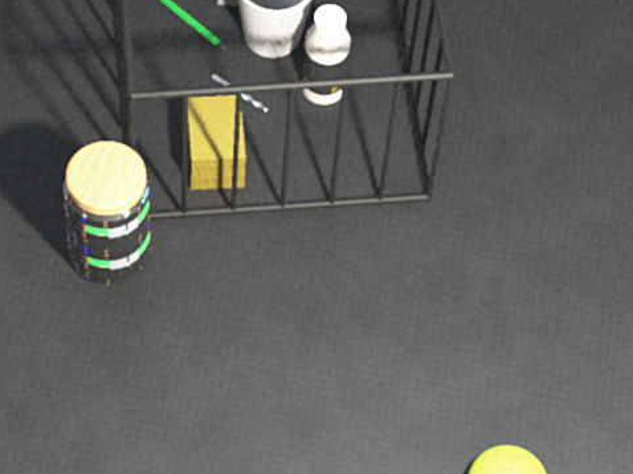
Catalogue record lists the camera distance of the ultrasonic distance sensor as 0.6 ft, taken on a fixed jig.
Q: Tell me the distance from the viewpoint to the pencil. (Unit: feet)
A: 7.1 ft
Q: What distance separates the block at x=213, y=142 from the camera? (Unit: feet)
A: 6.7 ft
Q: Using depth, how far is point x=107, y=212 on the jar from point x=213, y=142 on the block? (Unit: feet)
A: 0.6 ft
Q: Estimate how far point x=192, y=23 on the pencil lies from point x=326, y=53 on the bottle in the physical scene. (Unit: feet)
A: 0.6 ft
